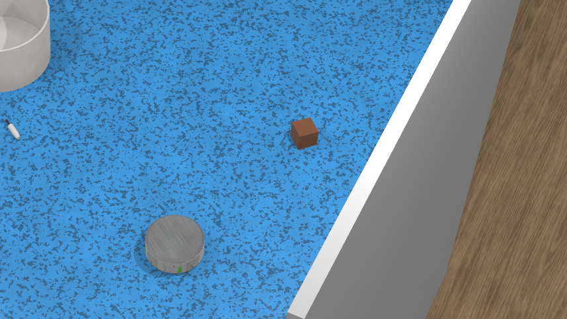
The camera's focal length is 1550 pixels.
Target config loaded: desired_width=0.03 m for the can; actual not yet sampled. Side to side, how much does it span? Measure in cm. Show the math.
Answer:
Distance from the camera ~ 220.5 cm
Opposite edges: (145, 244), (203, 244)
Size in pixels = 203 - 145 = 58 px
True size = distance from the camera * size in pixels / focal length = 220.5 * 58 / 1550 = 8.3 cm
